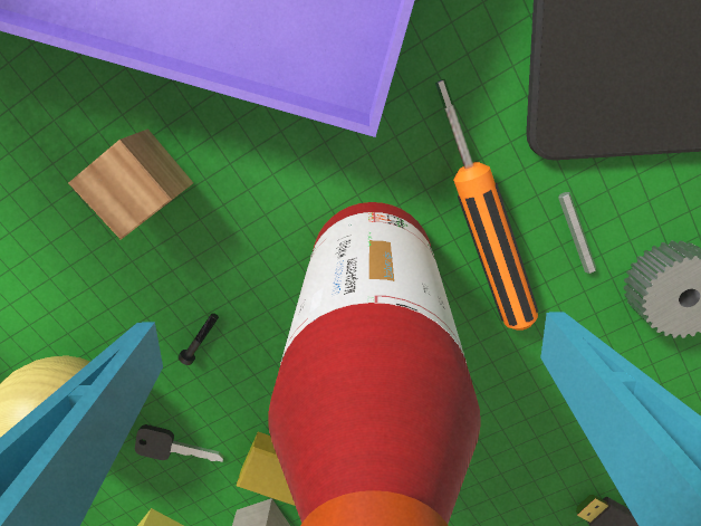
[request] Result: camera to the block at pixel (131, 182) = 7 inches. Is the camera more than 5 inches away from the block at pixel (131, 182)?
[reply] yes
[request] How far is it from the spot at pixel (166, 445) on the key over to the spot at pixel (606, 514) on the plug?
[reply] It comes to 8 inches.
